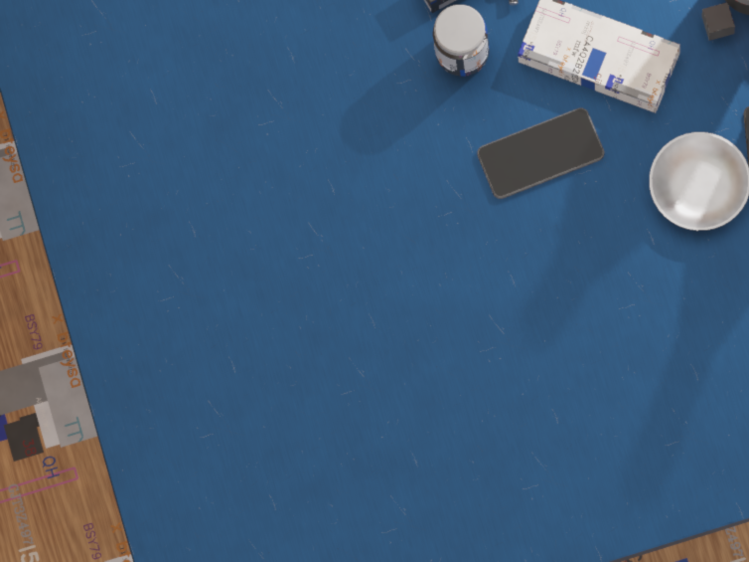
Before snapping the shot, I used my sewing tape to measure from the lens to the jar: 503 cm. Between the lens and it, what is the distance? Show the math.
Depth ≈ 503.0 cm (as stated)
There's nothing to calculate: the depth is 503.0 cm.
